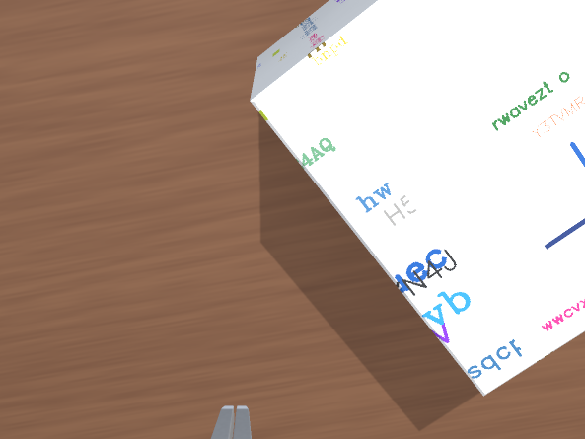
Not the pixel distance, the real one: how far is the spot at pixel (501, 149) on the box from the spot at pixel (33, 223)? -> Roughly 19.1 centimeters
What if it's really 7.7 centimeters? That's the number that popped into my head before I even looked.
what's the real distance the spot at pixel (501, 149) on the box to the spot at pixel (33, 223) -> Roughly 19.1 centimeters
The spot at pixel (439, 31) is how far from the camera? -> Roughly 17.7 centimeters
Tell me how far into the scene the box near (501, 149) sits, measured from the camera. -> Roughly 18.7 centimeters
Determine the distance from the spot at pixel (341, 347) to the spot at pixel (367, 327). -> Roughly 1.4 centimeters
